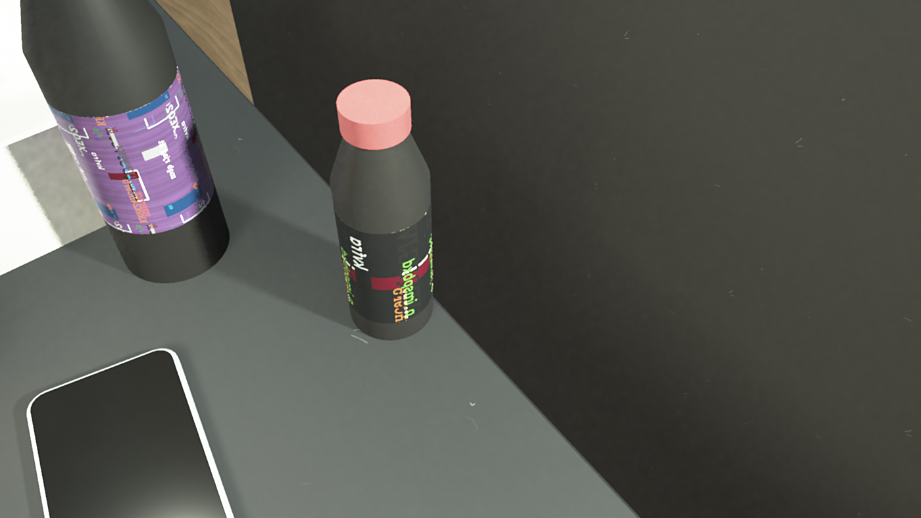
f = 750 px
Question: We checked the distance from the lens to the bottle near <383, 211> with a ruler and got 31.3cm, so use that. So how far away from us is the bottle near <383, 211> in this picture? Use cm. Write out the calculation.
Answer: Distance = 31.3 cm, as given
Answer: 31.3 cm
